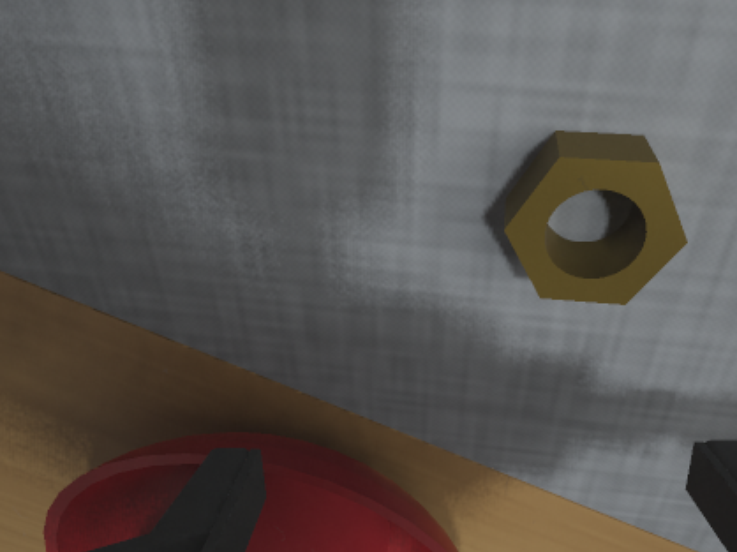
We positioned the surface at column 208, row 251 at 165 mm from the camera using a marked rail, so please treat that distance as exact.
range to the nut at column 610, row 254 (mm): 128
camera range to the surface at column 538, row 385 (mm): 164
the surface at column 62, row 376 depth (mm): 205
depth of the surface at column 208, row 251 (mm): 165
